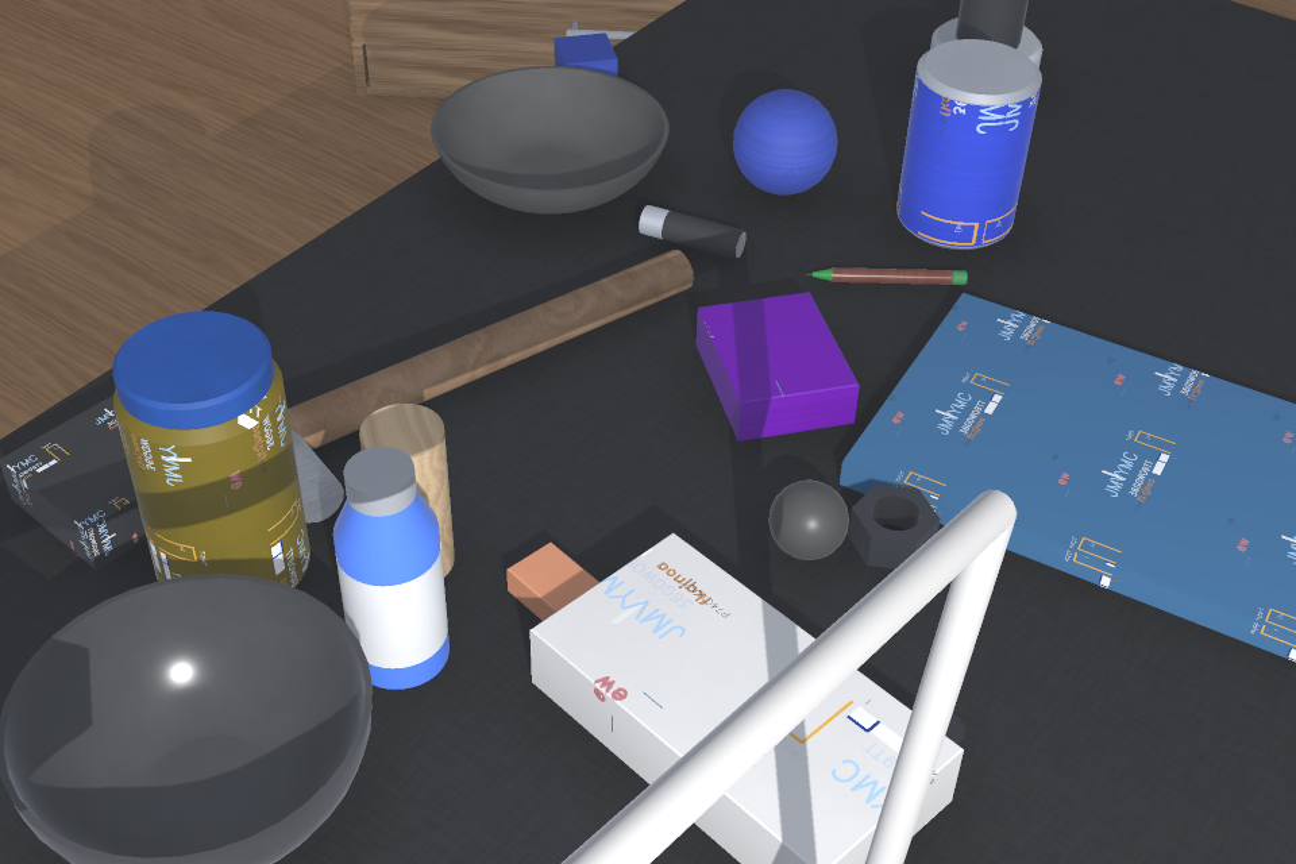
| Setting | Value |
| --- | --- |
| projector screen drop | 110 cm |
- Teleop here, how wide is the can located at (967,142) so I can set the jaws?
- 7.3 cm.
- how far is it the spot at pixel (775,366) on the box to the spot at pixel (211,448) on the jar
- 32 cm.
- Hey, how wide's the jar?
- 7.2 cm.
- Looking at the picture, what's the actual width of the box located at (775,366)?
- 7.3 cm.
